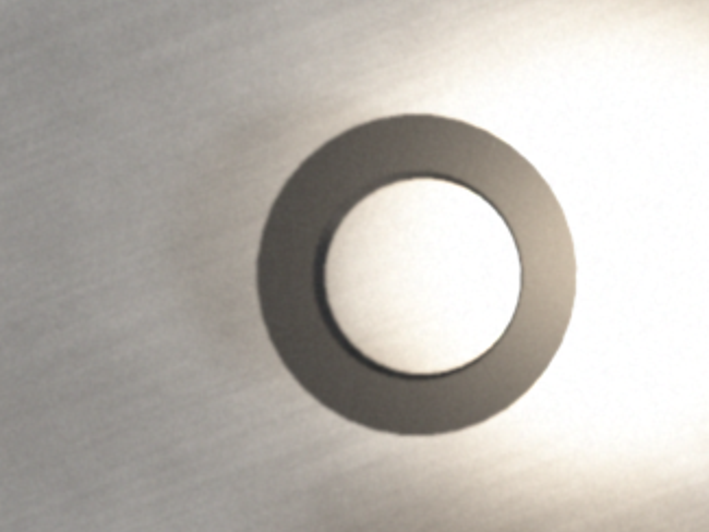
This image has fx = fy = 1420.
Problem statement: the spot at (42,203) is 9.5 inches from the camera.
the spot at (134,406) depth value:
9.4 inches
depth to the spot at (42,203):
9.5 inches
